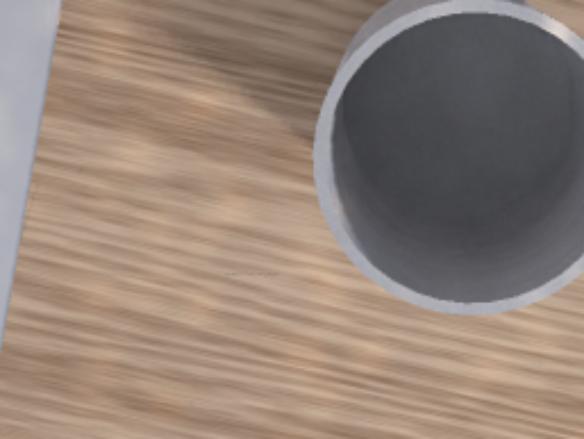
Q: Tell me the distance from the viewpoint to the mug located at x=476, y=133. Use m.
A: 0.368 m
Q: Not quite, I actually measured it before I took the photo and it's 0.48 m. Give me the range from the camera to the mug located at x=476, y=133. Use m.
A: 0.48 m
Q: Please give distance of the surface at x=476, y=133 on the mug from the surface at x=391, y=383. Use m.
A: 0.113 m
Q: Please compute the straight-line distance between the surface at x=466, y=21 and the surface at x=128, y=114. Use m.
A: 0.142 m
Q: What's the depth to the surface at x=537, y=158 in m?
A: 0.48 m
